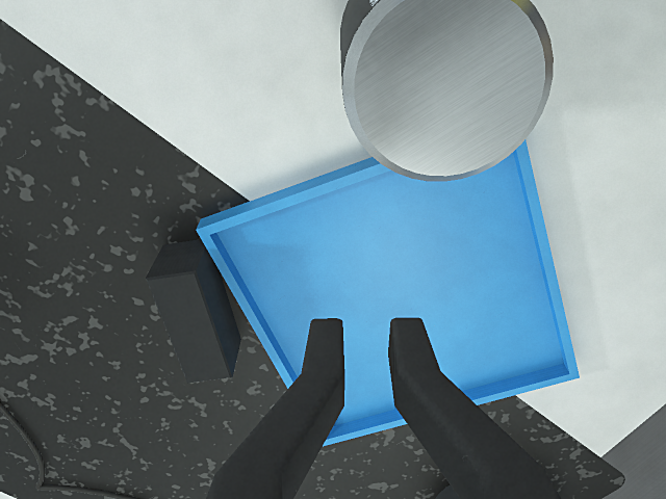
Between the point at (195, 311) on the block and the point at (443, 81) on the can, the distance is 0.2 meters.
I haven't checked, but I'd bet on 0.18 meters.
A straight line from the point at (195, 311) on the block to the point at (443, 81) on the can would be 0.2 meters long.
